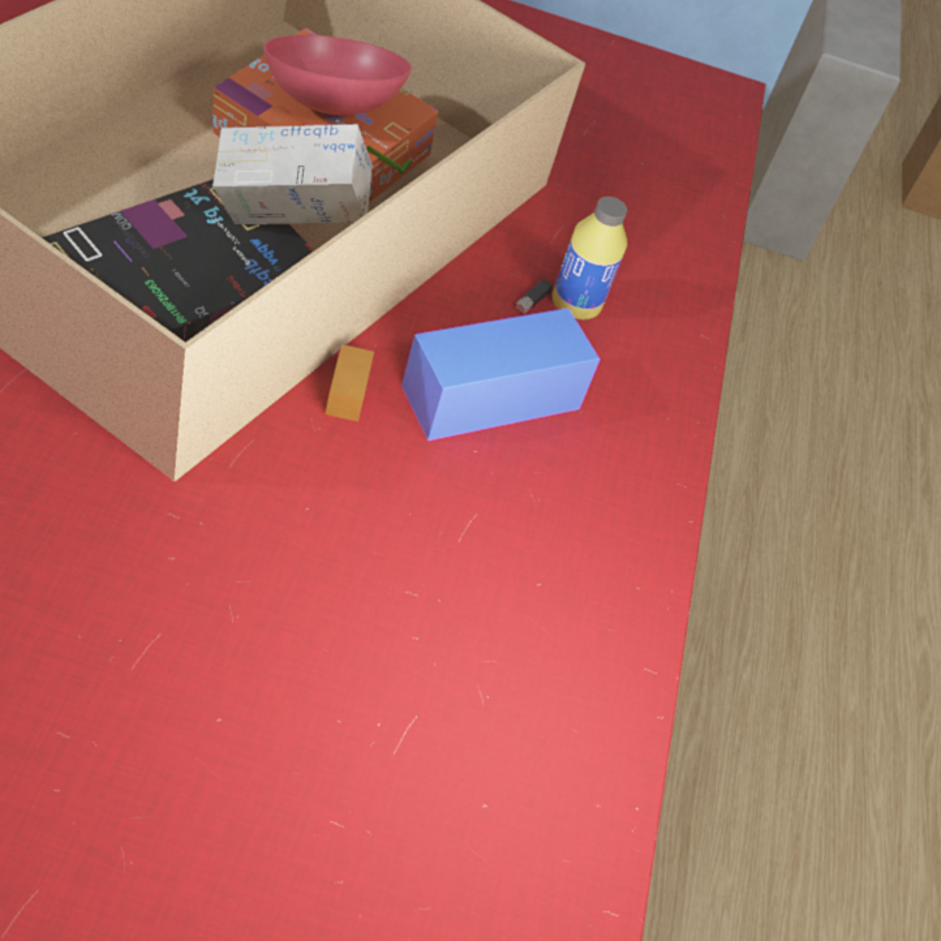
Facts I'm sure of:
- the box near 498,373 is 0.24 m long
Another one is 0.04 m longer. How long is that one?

It works out to 0.28 m.

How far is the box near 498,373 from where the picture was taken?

That's 1.63 m.

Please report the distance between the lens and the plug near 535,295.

The depth is 1.86 m.

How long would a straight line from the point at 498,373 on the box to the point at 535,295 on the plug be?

It comes to 0.26 m.

